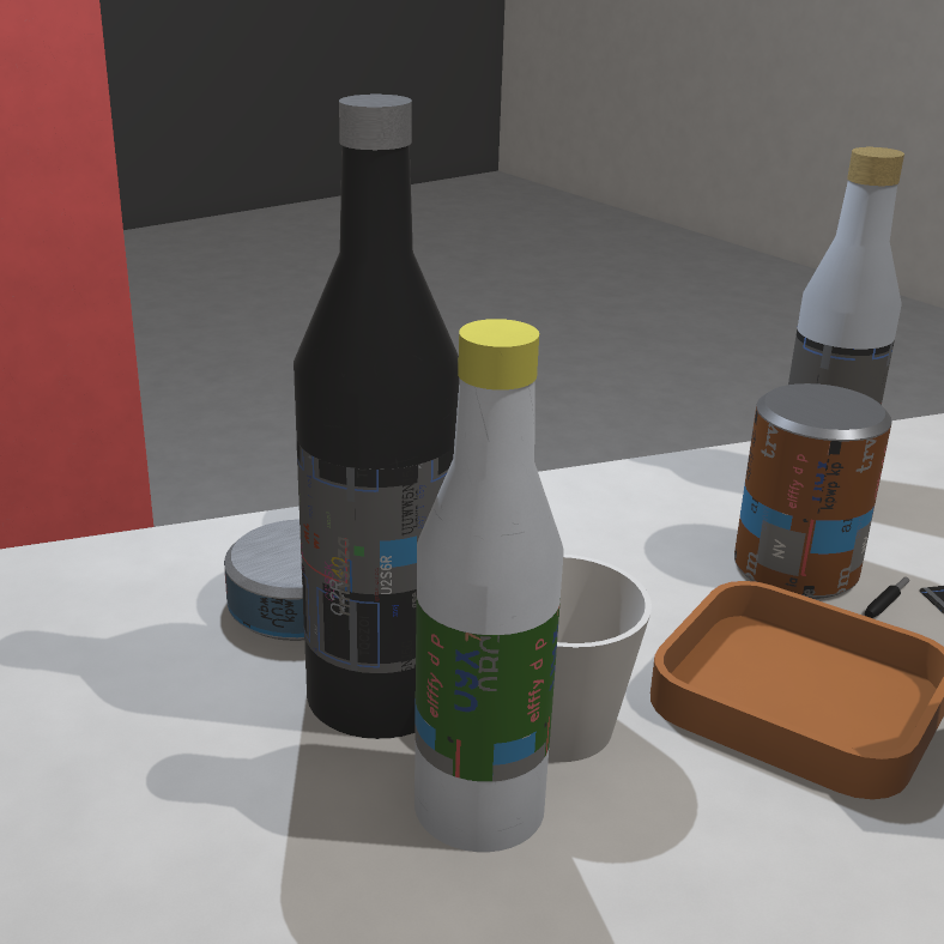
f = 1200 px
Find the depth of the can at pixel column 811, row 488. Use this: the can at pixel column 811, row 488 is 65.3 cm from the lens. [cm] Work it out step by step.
Distance from the camera = 65.3 cm (given)
Answer: 65.3 cm
